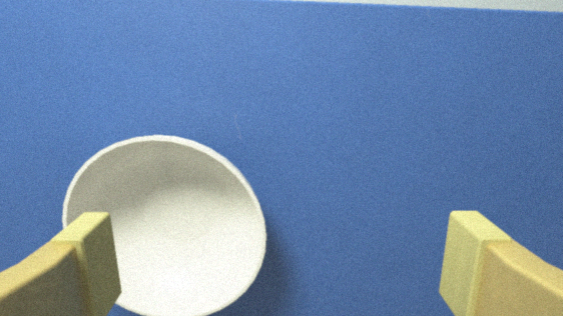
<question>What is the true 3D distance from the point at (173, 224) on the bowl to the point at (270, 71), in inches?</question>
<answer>6.9 inches</answer>
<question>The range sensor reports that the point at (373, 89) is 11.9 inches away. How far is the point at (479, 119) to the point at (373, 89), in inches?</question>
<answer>3.9 inches</answer>
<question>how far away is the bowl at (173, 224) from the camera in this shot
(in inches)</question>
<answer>13.3 inches</answer>
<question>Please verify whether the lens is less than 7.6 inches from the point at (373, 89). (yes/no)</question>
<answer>No</answer>
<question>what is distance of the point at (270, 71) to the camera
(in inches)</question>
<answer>11.7 inches</answer>
